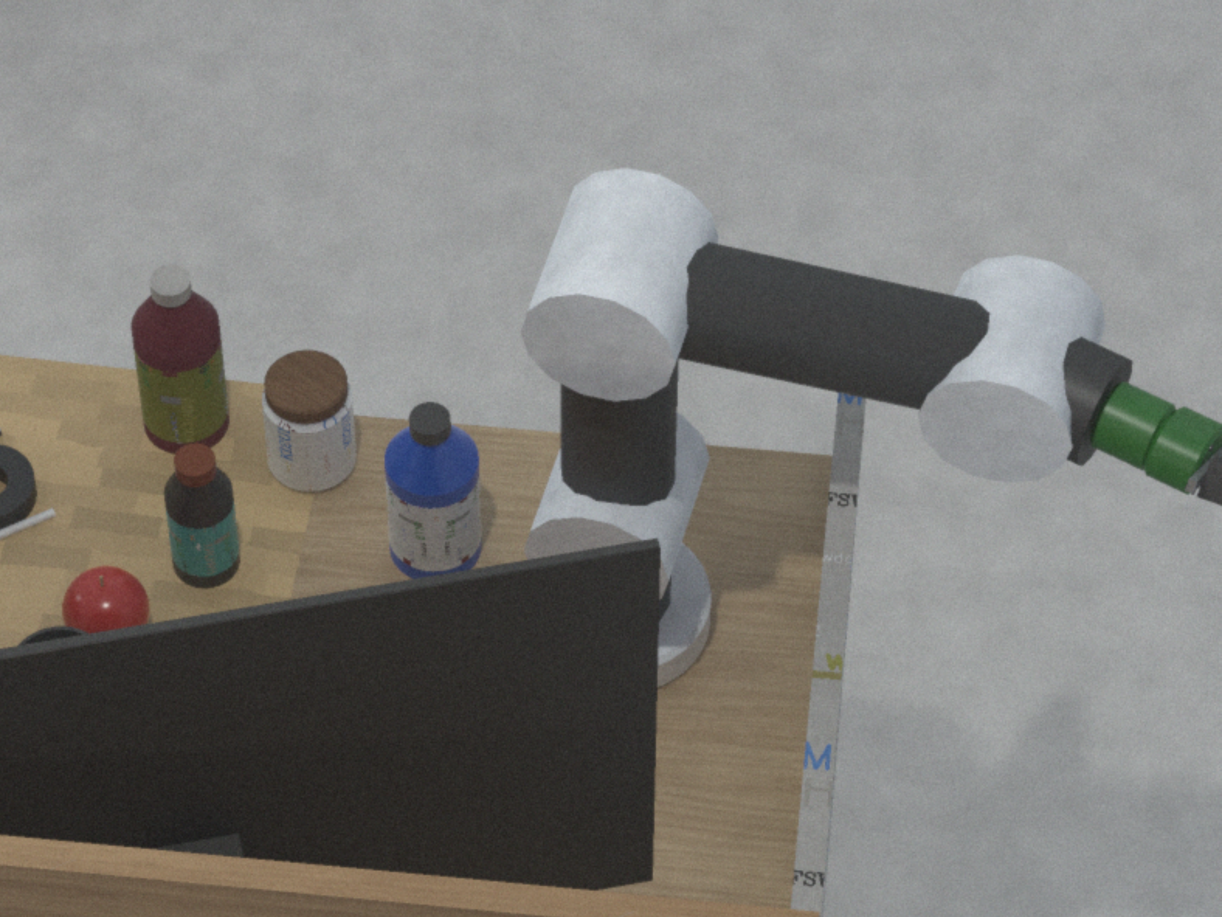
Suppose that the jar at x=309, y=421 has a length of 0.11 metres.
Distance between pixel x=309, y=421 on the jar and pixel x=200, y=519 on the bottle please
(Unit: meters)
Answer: 0.12 metres
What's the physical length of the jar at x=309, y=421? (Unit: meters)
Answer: 0.11 metres
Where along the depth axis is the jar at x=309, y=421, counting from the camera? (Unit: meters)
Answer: 3.27 metres
